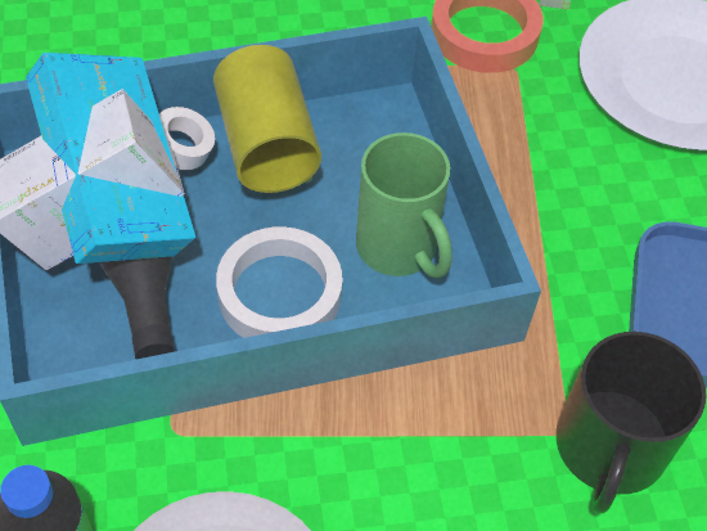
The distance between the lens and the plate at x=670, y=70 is 106.5 centimetres.
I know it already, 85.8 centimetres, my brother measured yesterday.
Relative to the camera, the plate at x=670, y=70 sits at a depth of 85.8 centimetres.
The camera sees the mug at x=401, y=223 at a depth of 69.2 centimetres.
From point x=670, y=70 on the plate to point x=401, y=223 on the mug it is 29.9 centimetres.
